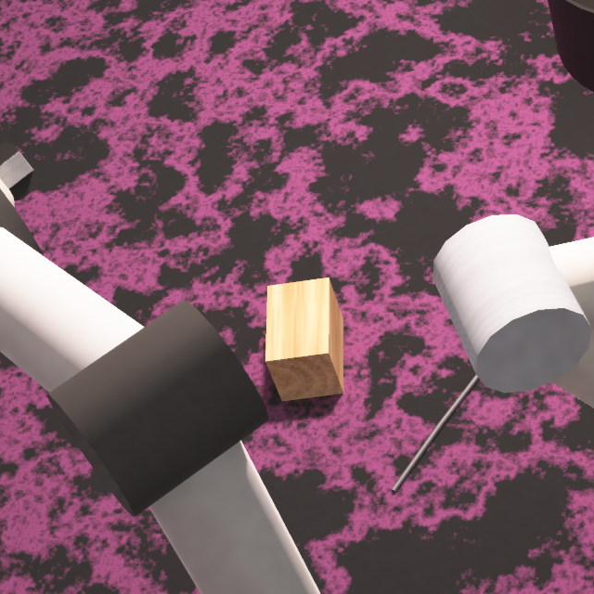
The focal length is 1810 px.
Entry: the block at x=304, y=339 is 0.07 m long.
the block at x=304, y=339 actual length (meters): 0.07
